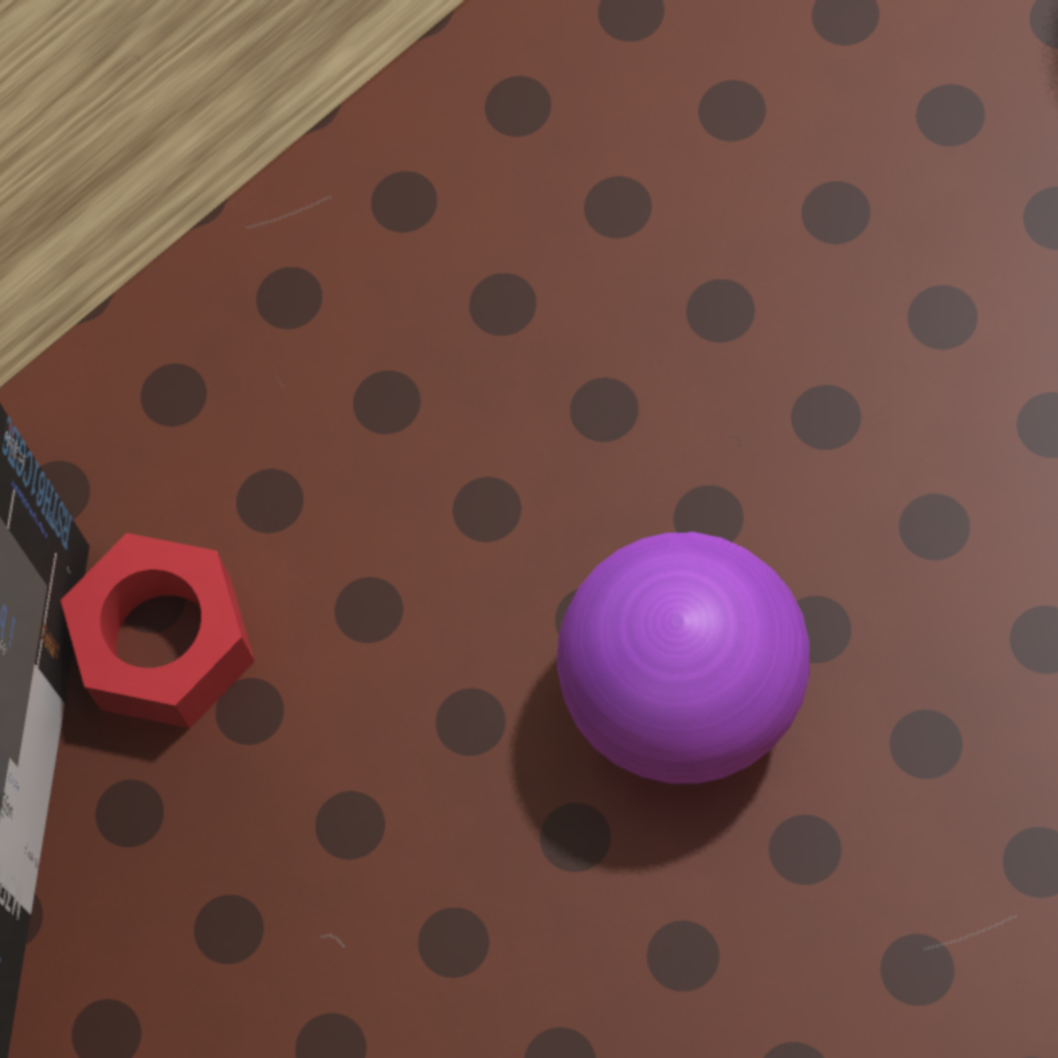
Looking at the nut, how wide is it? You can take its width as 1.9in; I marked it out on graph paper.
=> 1.9in
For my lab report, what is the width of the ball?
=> 2.7in
